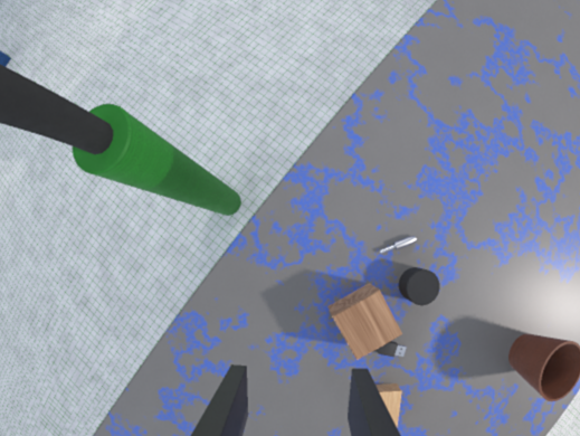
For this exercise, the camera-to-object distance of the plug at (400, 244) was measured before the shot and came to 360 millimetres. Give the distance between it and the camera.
360 millimetres
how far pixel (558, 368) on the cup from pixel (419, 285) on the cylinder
about 227 millimetres
